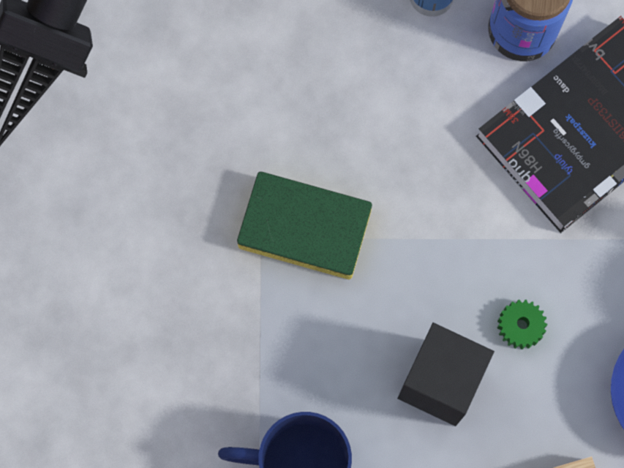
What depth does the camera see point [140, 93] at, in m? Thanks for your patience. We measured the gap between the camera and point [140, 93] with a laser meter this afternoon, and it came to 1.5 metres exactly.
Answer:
1.5 metres
